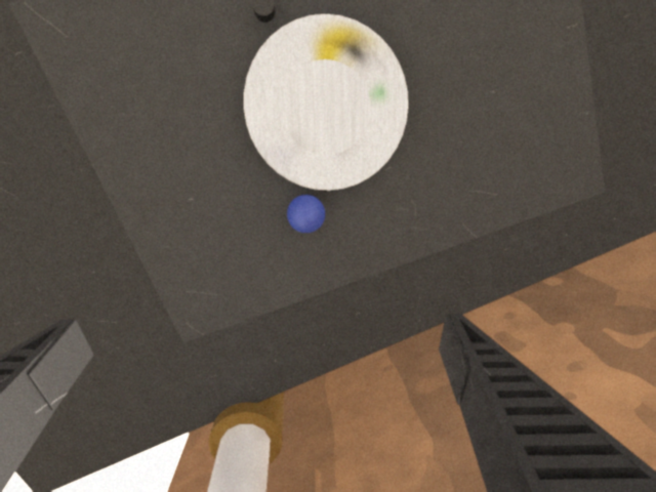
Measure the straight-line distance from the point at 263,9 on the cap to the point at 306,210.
18.8 cm
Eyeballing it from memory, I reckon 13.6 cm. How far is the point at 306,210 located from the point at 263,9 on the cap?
18.8 cm
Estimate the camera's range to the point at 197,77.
35.6 cm
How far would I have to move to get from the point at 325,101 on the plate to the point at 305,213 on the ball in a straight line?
11.7 cm
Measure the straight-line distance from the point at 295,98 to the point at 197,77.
9.8 cm
